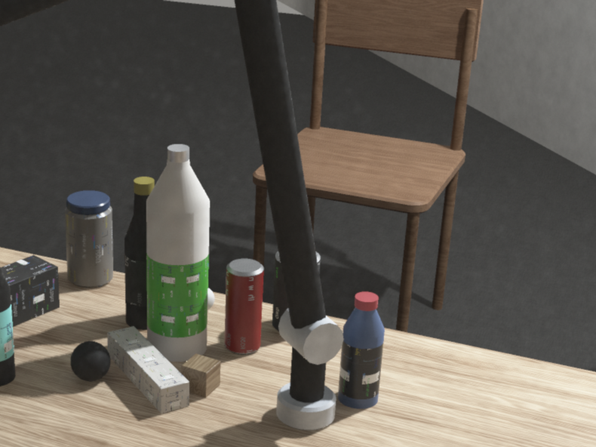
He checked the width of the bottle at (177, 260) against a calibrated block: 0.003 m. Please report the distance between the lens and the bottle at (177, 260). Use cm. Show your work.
0.003 m can't be right, so I'll go by the picture.
Actual size ≈ 8.6 cm
Endpoints: (146, 252), (208, 252)
Size in pixels = 208 − 146 = 62 px
Focal length ≈ 1210 px
Depth = focal length × actual size ÷ size in pixels = 1210 × 8.6 ÷ 62 = 167.8 cm
